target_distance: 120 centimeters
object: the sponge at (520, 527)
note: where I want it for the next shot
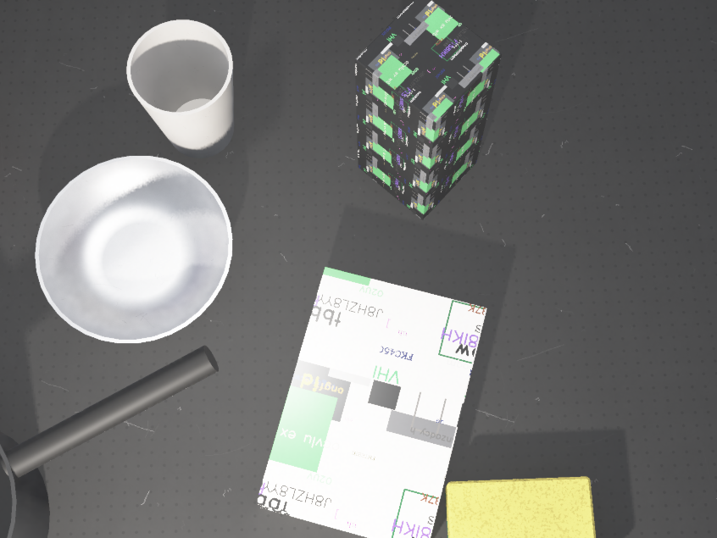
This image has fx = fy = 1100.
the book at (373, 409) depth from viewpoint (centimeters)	87
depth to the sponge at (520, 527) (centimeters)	84
